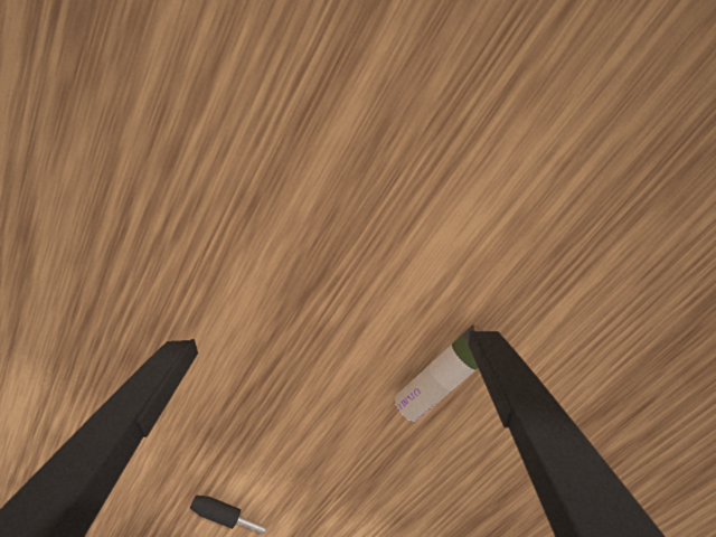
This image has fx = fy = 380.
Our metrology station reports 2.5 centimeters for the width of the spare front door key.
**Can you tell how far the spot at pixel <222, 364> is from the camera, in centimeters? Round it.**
Roughly 18 centimeters.

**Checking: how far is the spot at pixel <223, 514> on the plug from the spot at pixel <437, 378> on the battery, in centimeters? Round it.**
Roughly 15 centimeters.

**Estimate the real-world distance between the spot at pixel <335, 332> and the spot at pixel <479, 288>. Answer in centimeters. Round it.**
Roughly 6 centimeters.

